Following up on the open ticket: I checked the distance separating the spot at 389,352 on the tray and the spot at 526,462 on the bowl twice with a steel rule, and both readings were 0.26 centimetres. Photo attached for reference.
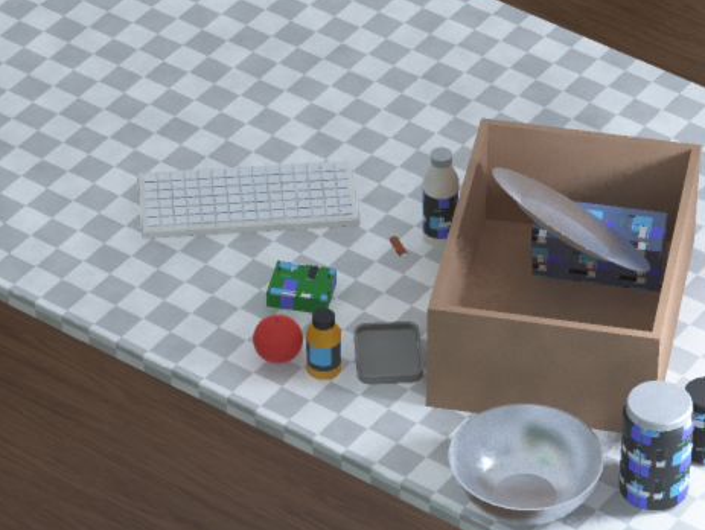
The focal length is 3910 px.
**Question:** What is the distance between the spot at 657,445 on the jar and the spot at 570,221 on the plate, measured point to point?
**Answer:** approximately 42 centimetres

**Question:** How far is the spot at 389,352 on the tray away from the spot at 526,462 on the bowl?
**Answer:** It looks closer to 28 centimetres, so I'd double-check that 0.26 centimetres.

